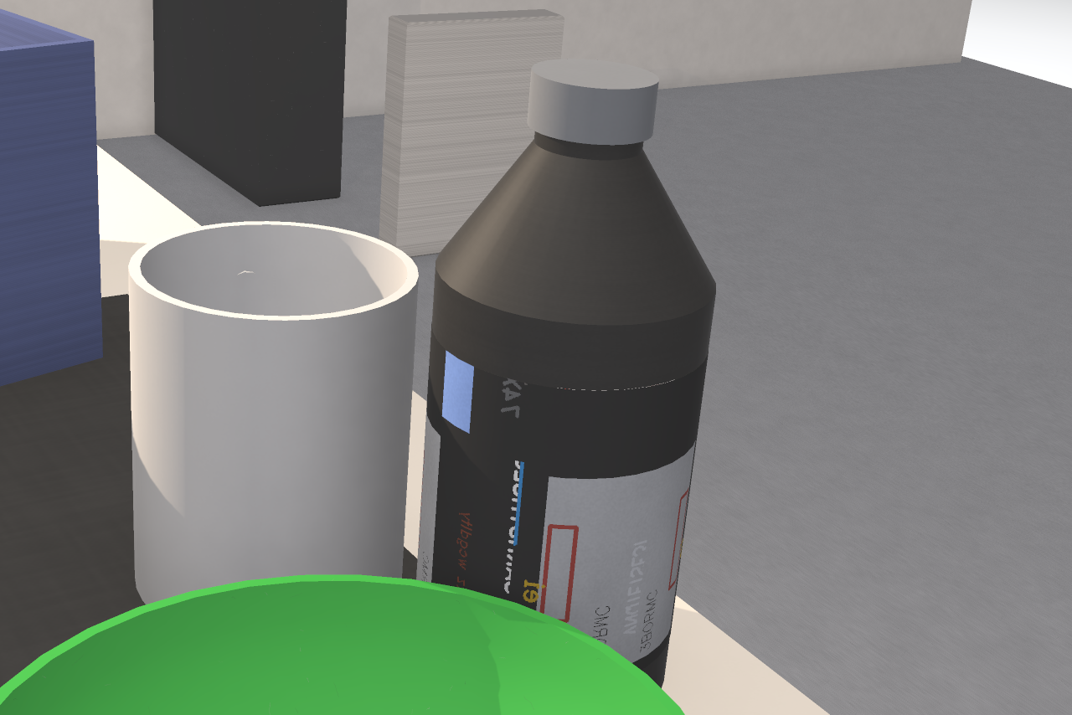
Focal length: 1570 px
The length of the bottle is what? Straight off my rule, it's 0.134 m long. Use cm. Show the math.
Real size ≈ 13.4 cm (as stated)
So the length is 13.4 cm.
